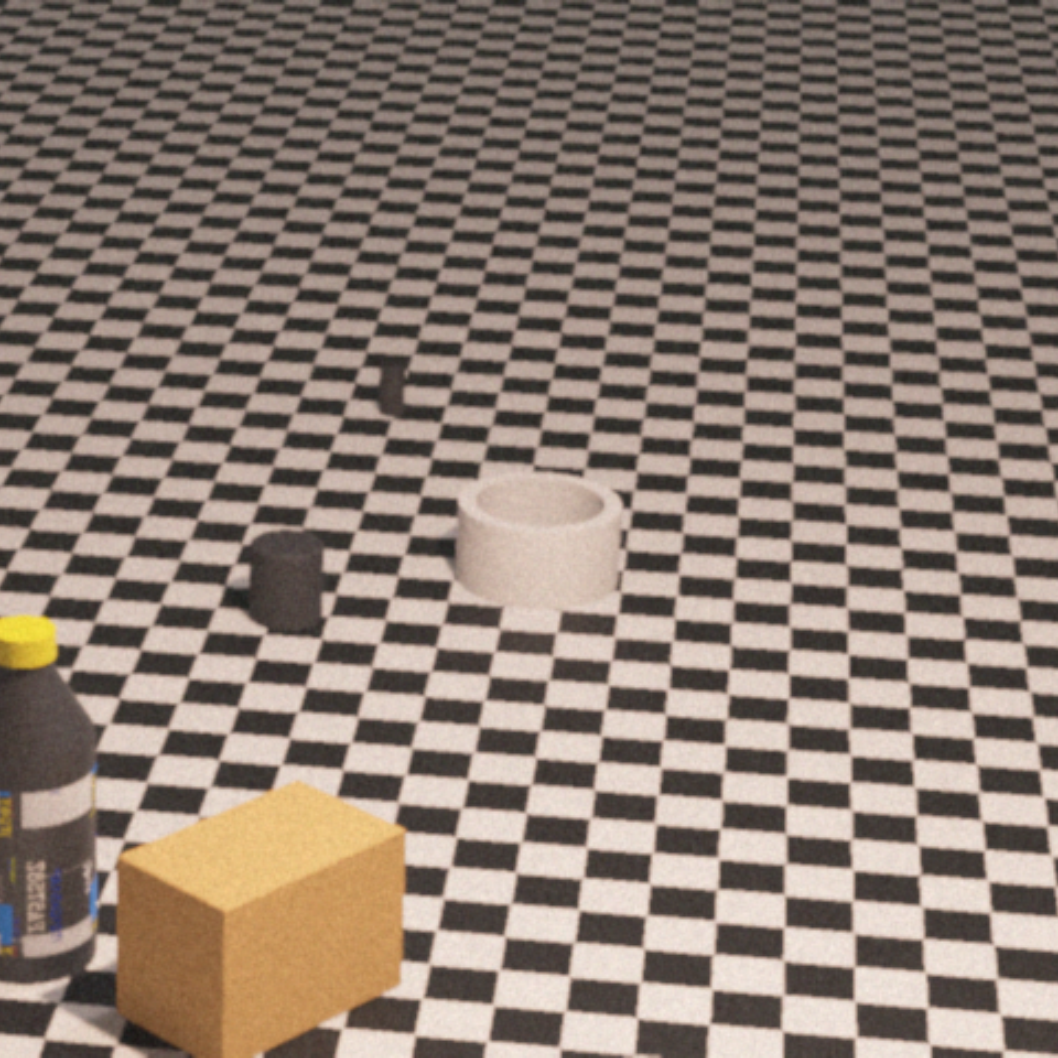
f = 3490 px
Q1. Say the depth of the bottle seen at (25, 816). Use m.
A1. Around 1.59m.

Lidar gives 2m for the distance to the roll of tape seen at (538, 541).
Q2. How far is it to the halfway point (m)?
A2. 1m.

